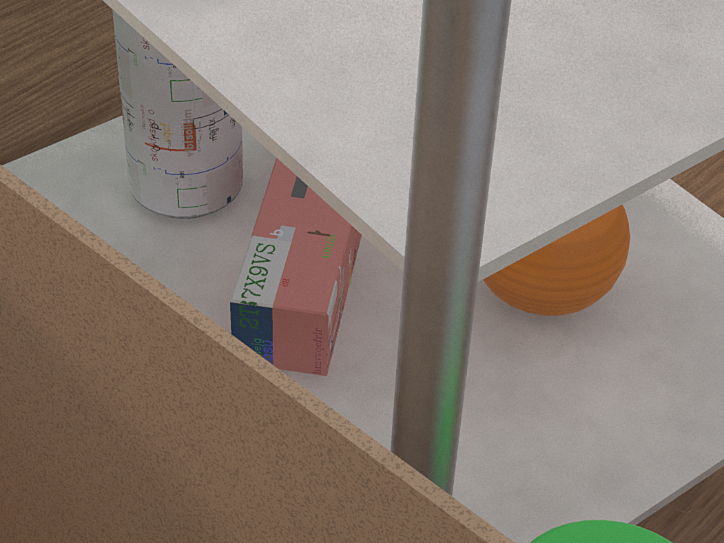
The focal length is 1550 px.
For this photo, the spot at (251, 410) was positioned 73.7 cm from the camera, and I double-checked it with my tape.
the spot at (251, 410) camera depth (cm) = 73.7
